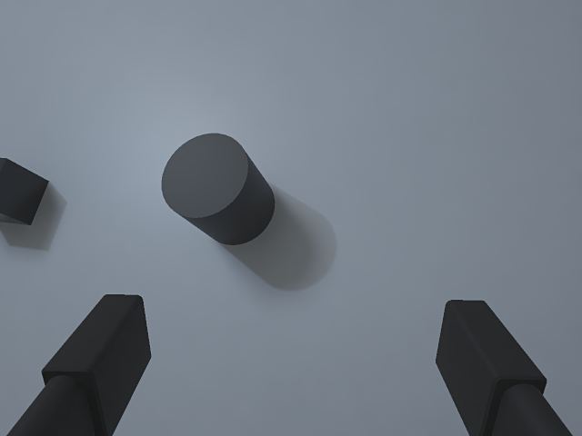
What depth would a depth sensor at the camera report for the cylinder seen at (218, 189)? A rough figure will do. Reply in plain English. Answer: About 17 cm.
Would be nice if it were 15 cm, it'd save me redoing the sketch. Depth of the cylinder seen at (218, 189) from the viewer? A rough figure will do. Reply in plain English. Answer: 17 cm from the camera.
